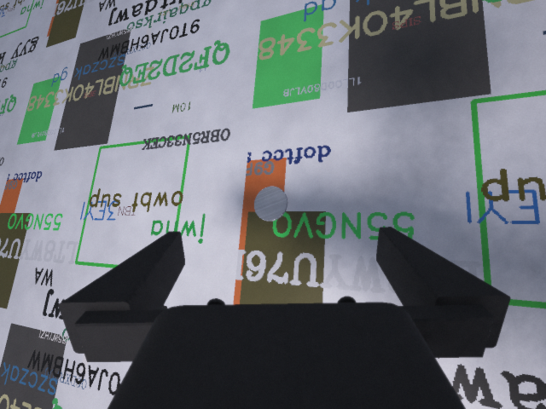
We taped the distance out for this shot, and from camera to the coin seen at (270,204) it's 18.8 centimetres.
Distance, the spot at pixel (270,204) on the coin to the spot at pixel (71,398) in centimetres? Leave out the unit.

20.4

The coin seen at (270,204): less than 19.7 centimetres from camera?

yes

